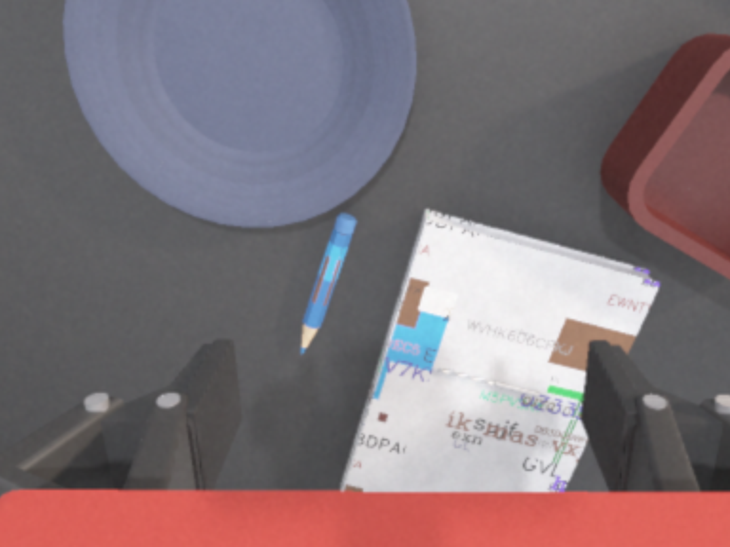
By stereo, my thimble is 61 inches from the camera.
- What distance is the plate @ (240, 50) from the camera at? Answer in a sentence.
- The distance from the camera to the plate @ (240, 50) is 13.2 inches.
